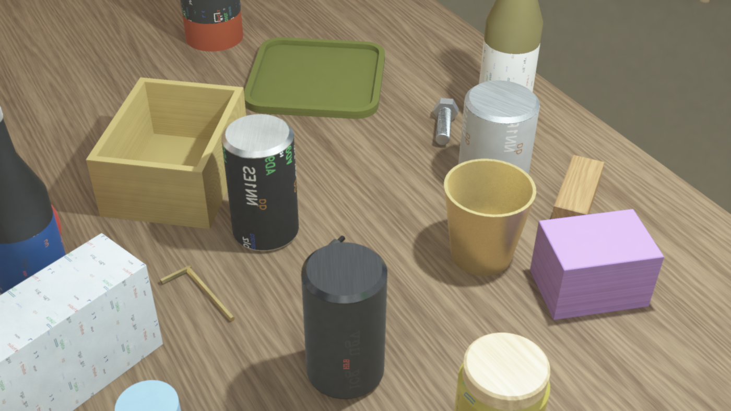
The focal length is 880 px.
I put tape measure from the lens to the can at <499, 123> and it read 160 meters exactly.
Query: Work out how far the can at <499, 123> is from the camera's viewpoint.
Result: I think there's been a mix-up: it looks like 0.849 meters, not 160 meters.
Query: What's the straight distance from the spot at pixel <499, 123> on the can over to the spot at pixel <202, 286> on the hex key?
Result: 0.321 meters
